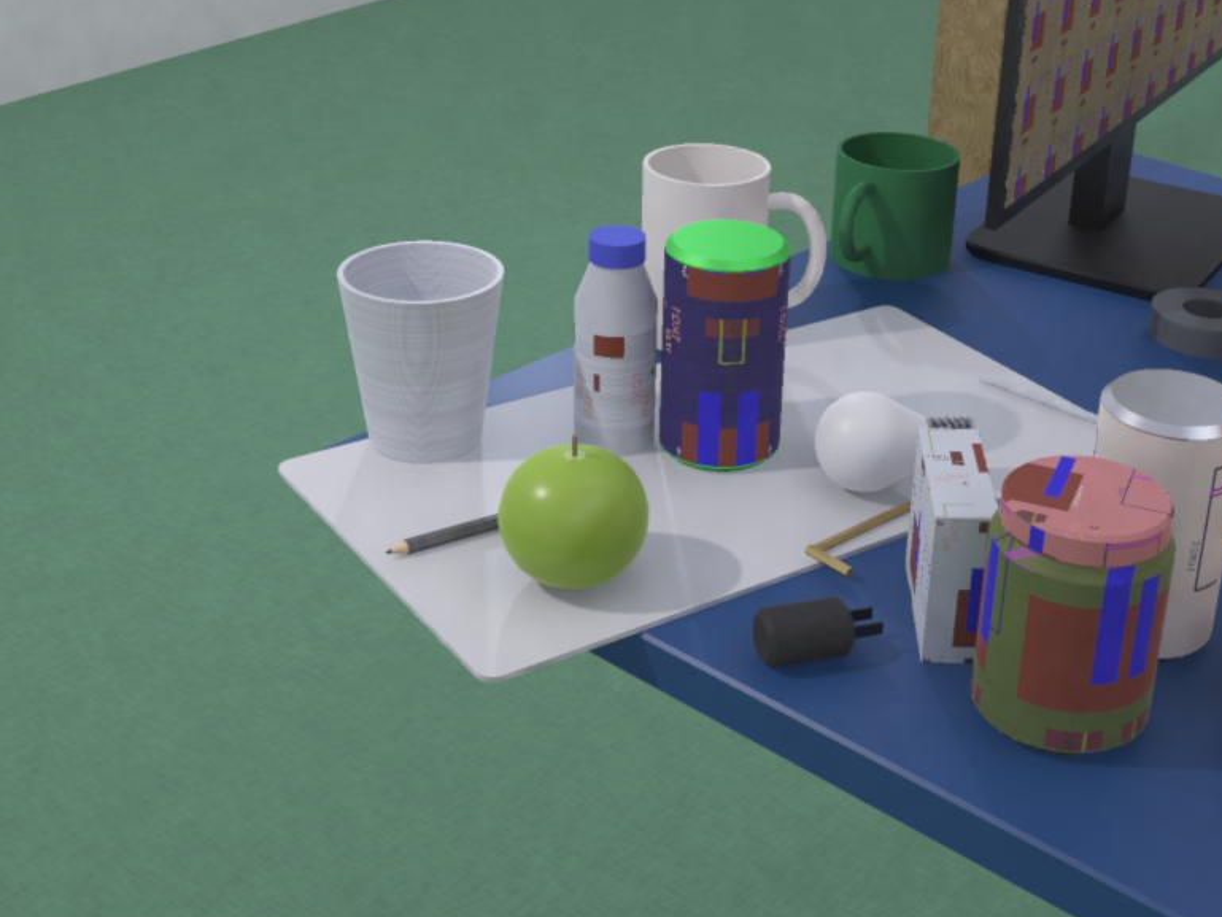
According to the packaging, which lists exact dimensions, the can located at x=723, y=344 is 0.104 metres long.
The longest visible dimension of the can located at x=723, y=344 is 0.104 metres.
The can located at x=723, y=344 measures 0.05 metres across.
